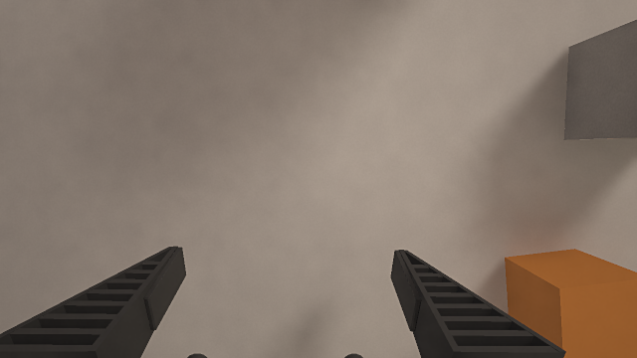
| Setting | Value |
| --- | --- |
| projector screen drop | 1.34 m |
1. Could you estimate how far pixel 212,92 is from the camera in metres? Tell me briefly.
About 0.14 m from the camera.
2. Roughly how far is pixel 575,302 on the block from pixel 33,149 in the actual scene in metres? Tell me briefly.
I get 0.24 m.
